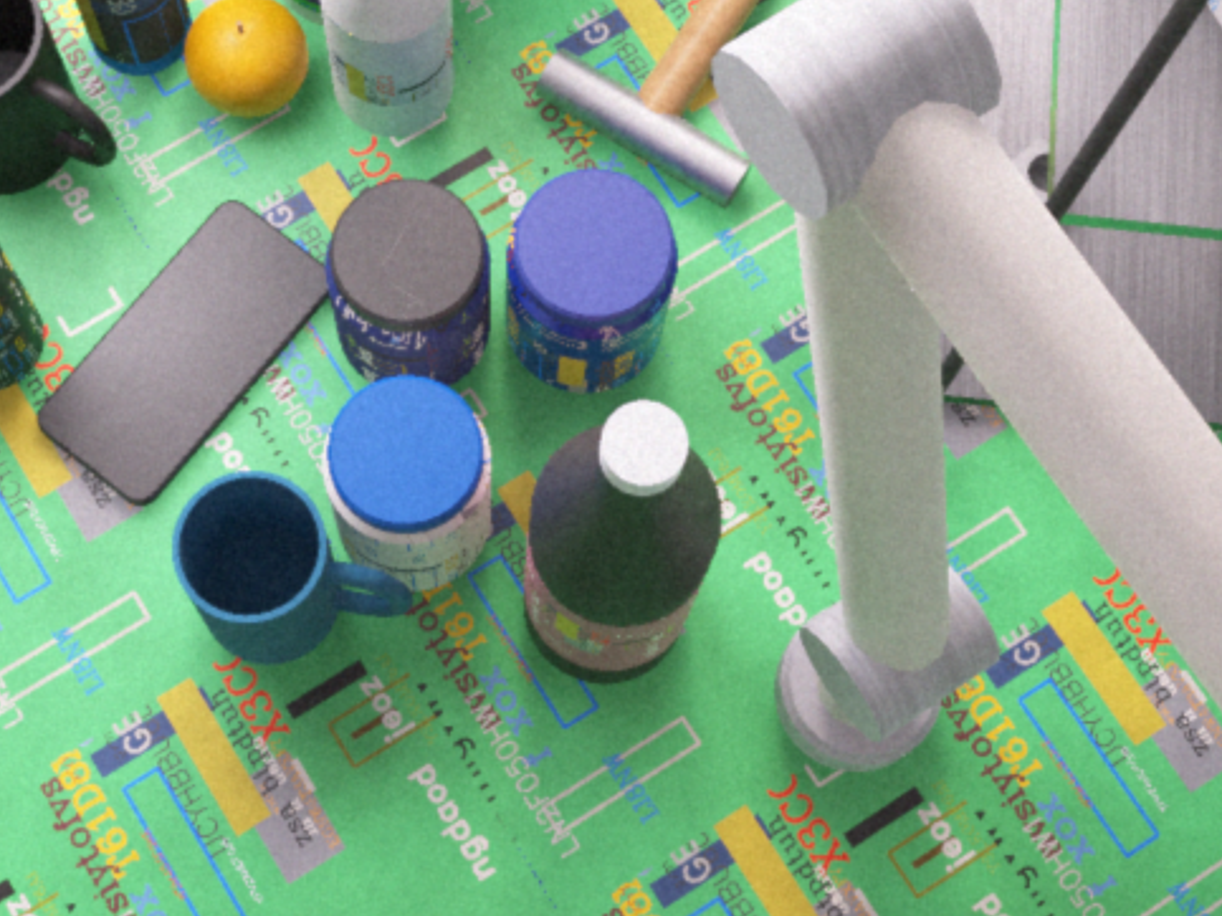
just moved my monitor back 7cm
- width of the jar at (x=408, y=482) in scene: 6.9cm
